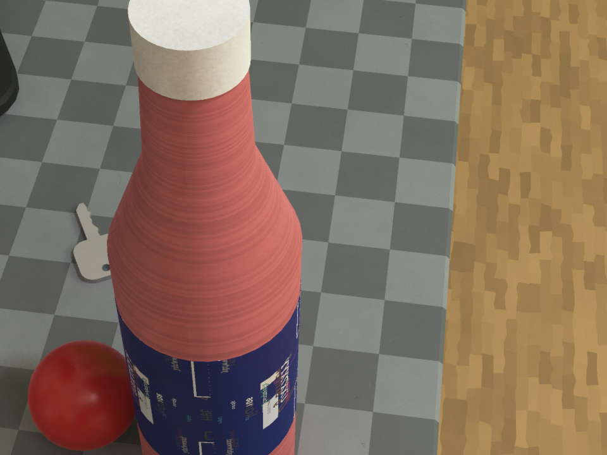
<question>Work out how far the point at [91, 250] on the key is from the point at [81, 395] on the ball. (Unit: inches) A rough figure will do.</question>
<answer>4in</answer>
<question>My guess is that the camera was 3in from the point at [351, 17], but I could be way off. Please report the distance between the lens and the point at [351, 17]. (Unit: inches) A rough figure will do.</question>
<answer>25in</answer>
